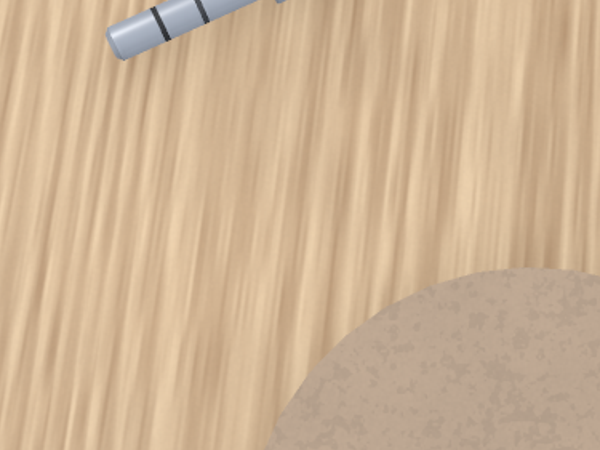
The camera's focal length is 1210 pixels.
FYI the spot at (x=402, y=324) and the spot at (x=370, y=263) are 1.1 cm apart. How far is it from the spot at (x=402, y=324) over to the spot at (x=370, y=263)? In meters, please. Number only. 0.011
